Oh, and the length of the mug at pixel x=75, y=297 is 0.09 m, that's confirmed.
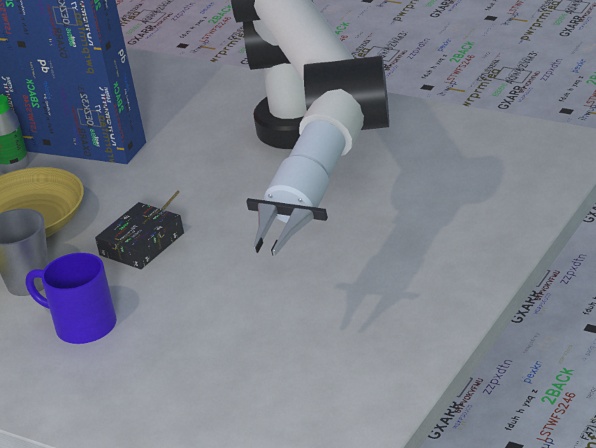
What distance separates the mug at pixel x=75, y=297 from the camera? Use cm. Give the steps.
Physical size = 9.0 cm (from the question)
Endpoints: (56, 258), (95, 340)
Size in the image = √((95 - 56)² + (340 - 258)²) = 91 px
Focal length ≈ 1700 px
Depth = focal length × physical size / size in the image = 1700 × 9.0 / 91 = 168.1 cm
